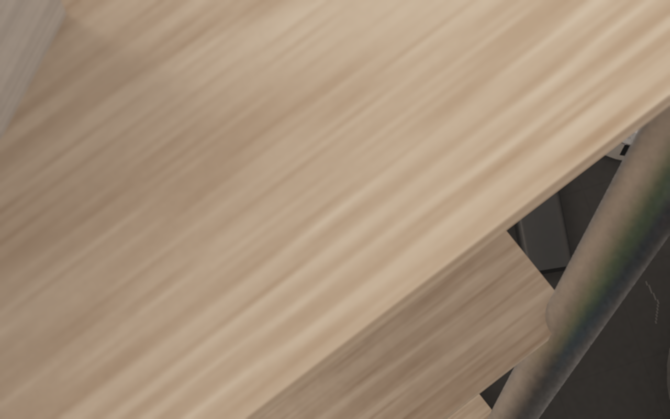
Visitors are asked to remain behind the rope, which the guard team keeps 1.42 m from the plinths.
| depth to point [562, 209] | 0.87 m |
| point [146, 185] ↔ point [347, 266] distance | 0.03 m |
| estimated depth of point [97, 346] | 0.33 m |
